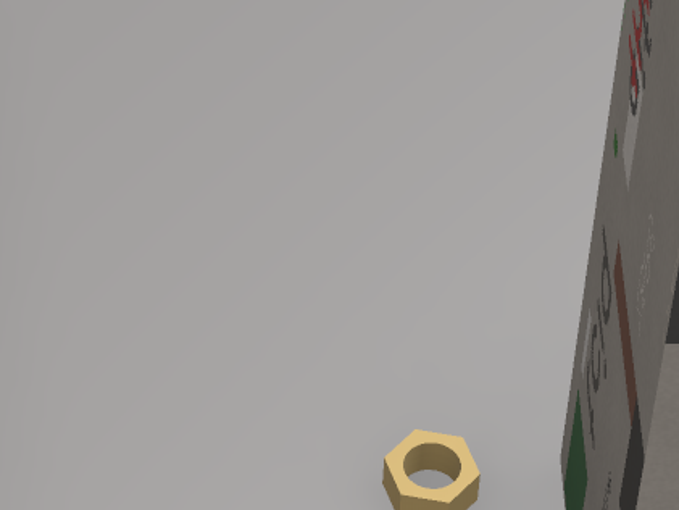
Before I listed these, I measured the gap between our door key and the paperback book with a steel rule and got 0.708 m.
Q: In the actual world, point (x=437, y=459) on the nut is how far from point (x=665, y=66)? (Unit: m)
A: Around 0.12 m
